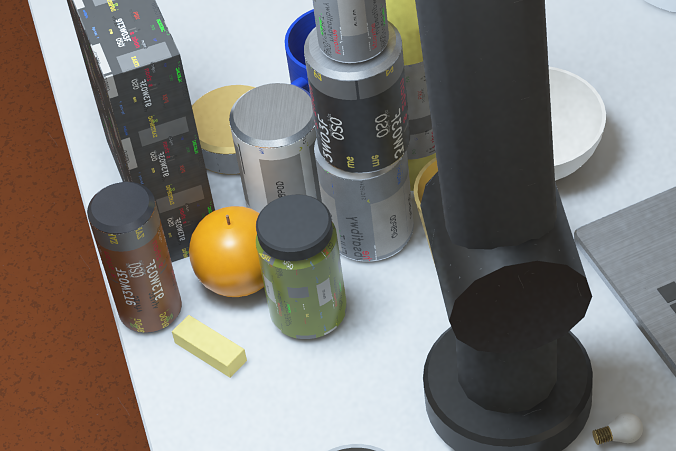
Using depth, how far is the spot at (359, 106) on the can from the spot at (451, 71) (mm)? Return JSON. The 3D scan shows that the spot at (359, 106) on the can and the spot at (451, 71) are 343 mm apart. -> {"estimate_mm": 343}
